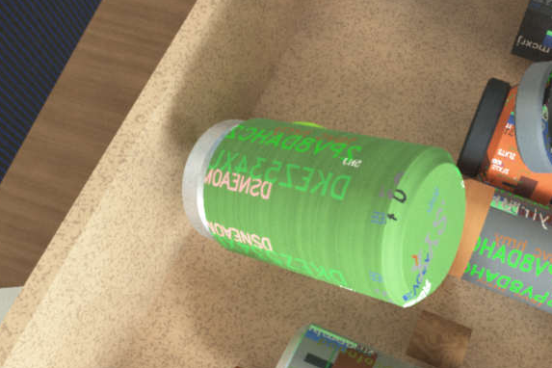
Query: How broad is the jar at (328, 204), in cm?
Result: The width of the jar at (328, 204) is 6.7 cm.
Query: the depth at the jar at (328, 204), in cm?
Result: The camera depth at the jar at (328, 204) is 26 cm.
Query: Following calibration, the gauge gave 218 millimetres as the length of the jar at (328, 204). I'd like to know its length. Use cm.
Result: Along its longest axis, the jar at (328, 204) measures 21.8 cm.
